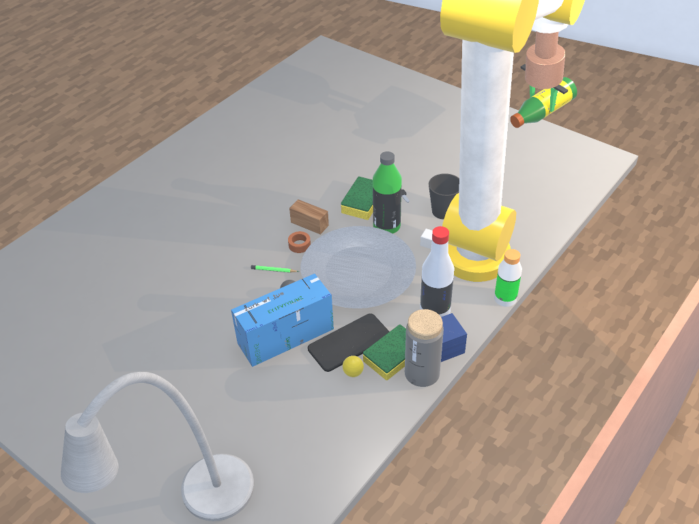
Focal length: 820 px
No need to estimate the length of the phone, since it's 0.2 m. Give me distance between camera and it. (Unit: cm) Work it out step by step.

Physical span = 20.0 cm (as stated)
Endpoints: (315, 360), (381, 324)
Span in pixels = √((381 - 315)² + (360 - 324)²) = 75 px
Distance = focal length × physical span / span in pixels = 820 × 20.0 / 75 = 218.7 cm
